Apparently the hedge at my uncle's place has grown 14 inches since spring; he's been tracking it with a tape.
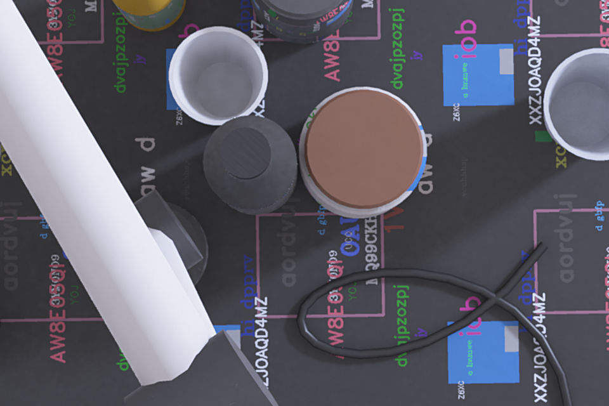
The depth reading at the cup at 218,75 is 51.5 inches.
